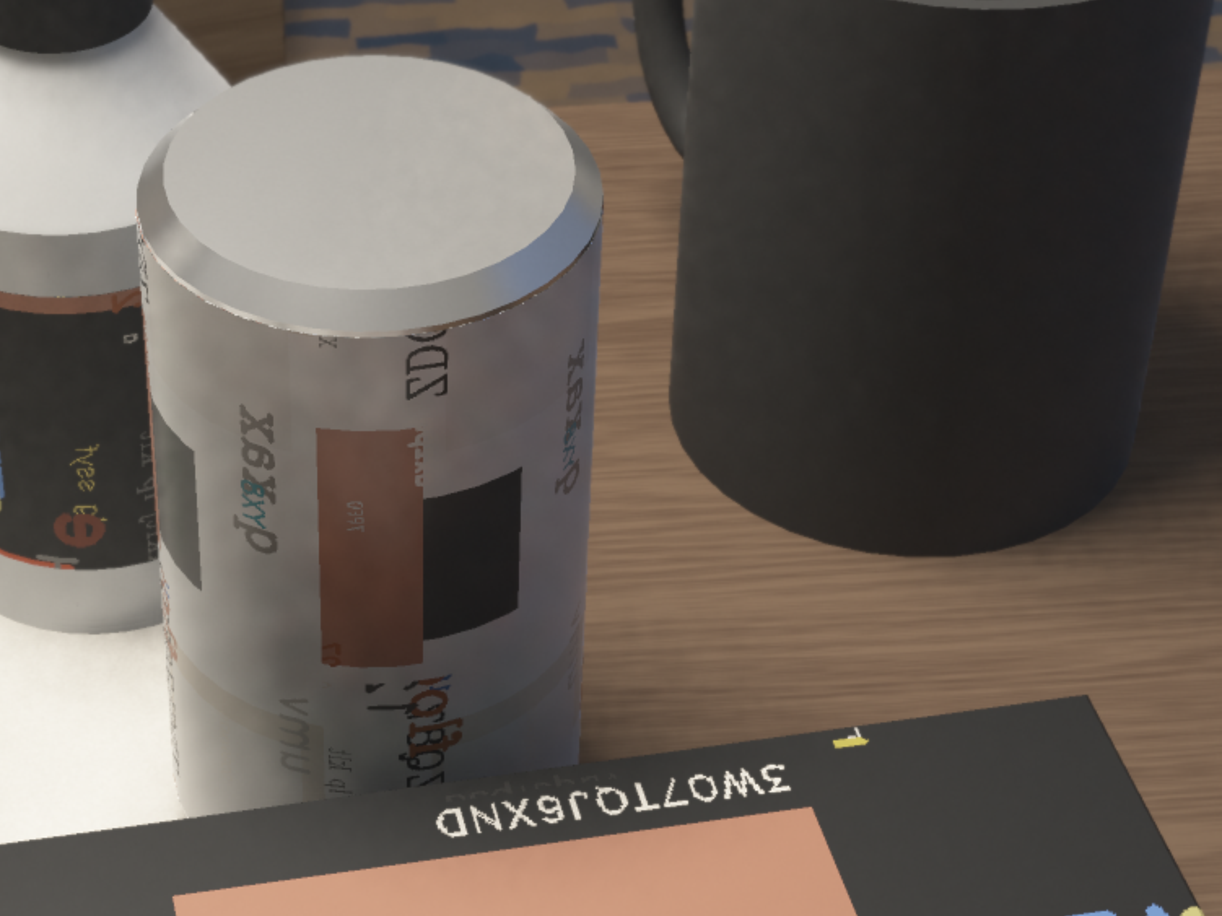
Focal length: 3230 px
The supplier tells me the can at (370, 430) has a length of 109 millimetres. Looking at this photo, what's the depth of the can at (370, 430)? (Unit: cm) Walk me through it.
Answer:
Real size: about 10.9 cm, as given
Opposite edges: (359, 55), (408, 786)
Size in the image = sqrt((408 - 359)^2 + (786 - 55)^2) = 733 px
Depth = focal length * real size / size in the image = 3230 * 10.9 / 733 = 48.0 cm
